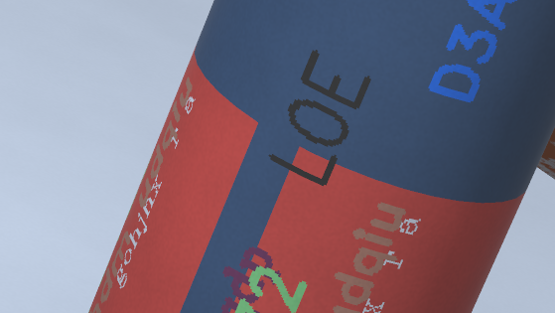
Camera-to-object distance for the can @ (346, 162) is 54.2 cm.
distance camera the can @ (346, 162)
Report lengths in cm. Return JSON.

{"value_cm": 54.2}

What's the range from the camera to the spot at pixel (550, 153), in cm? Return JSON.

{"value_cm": 331.7}

